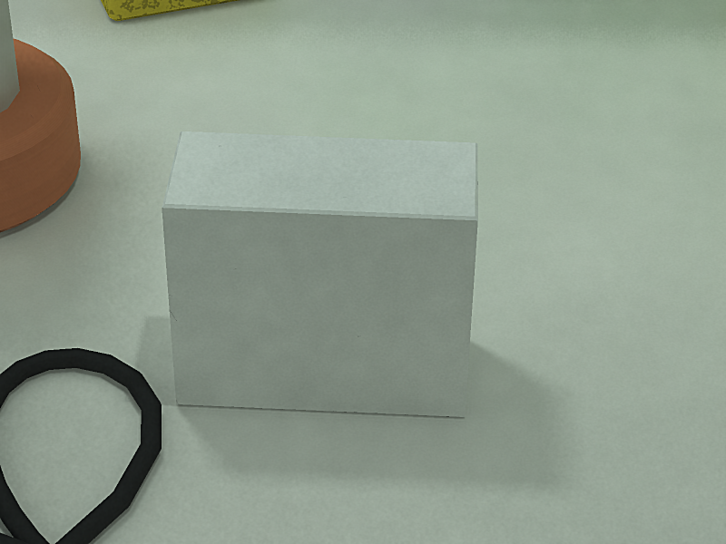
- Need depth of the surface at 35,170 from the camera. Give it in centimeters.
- 58.1 cm
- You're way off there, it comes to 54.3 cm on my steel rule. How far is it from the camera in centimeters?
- 54.3 cm
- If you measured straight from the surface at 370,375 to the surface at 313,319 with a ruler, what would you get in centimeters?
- 2.5 cm
